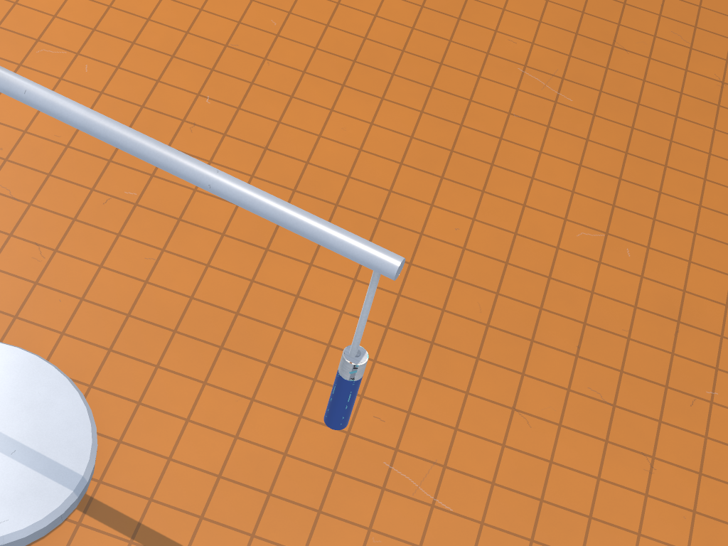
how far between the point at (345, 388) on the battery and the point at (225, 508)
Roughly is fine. Roughly 0.2 meters.
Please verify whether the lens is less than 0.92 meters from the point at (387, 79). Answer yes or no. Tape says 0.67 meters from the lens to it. yes
